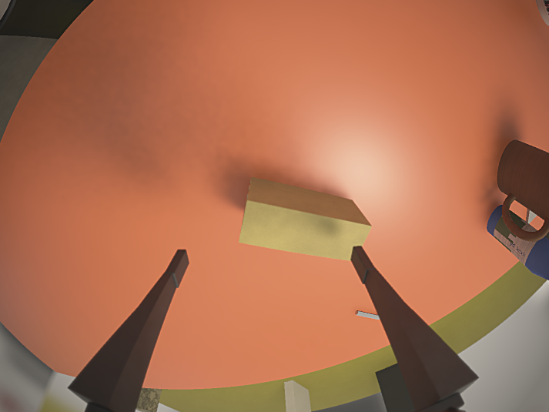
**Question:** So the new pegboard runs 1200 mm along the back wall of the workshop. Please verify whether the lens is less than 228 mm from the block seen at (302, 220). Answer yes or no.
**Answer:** Yes.

